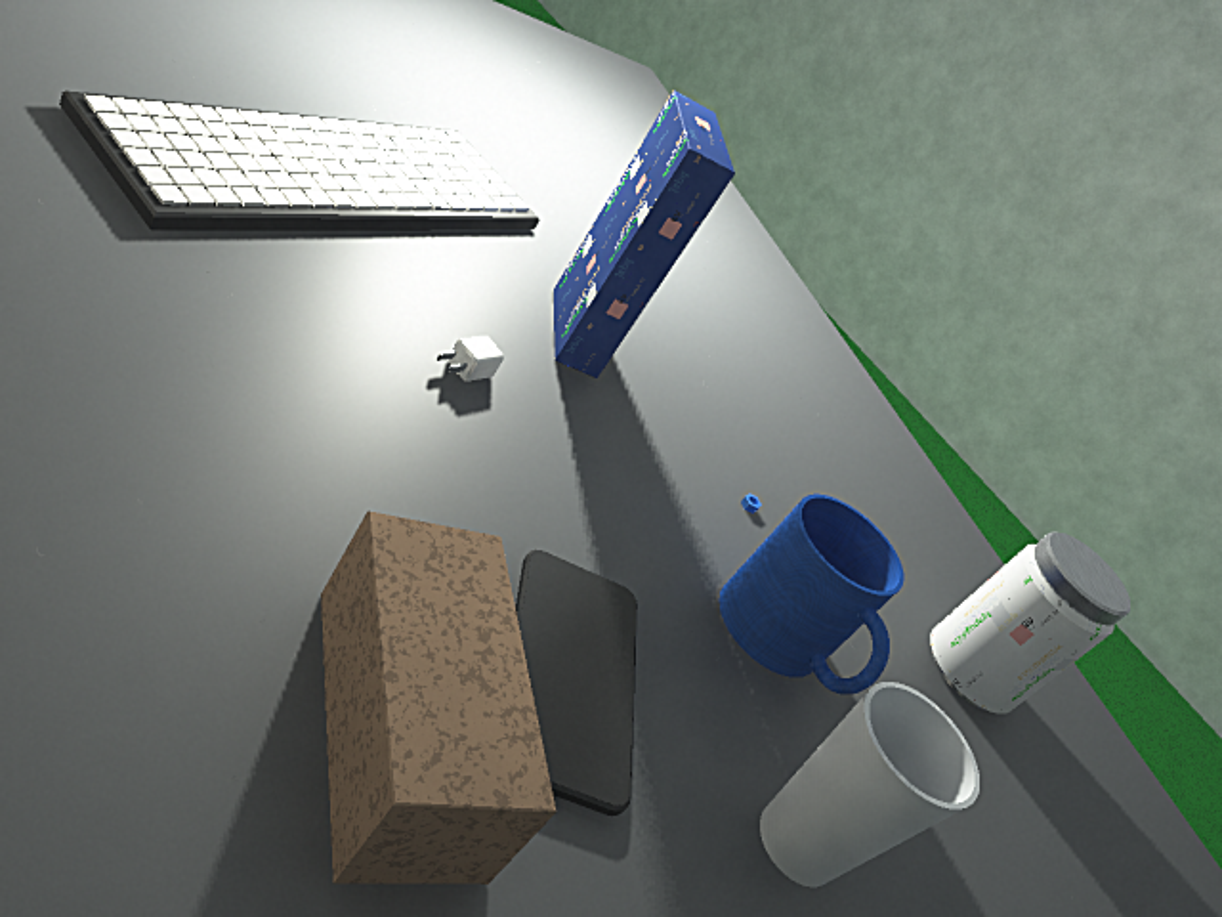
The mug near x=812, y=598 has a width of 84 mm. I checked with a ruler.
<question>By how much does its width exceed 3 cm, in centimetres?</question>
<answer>5.4 cm</answer>
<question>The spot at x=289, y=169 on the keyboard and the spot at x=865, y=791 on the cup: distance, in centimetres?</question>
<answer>48.1 cm</answer>
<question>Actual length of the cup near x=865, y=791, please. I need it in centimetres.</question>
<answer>9.8 cm</answer>
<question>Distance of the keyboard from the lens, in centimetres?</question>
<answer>62.8 cm</answer>
